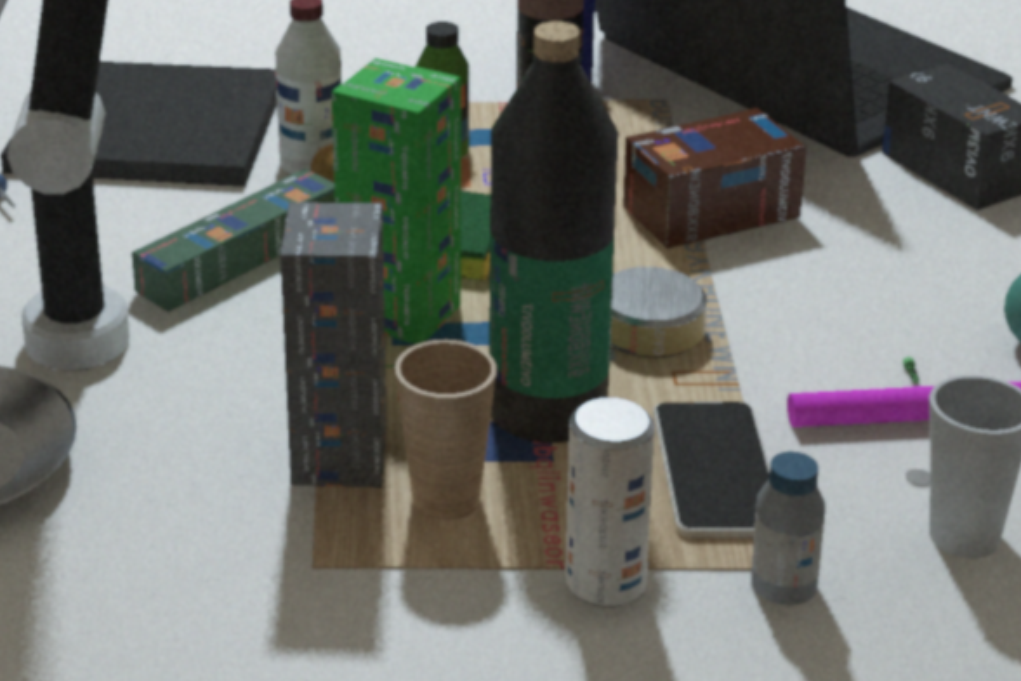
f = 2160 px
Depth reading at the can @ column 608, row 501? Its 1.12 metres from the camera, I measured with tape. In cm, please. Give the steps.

Depth = 112.0 cm (as stated)
So the depth is 112.0 cm.
